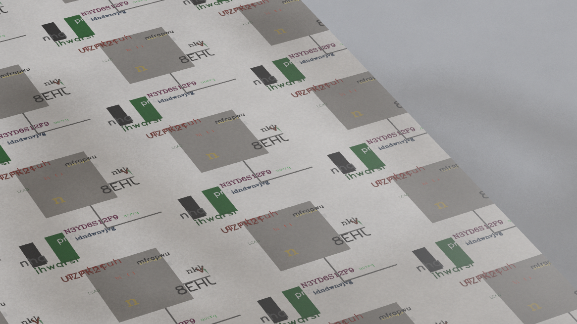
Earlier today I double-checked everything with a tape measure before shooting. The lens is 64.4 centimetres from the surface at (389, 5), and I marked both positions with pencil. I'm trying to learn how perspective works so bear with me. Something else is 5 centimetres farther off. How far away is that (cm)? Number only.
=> 69.4
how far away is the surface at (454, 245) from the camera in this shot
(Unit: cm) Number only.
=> 54.5
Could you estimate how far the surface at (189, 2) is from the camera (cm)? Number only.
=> 62.5
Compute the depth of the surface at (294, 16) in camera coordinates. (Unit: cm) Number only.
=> 62.2
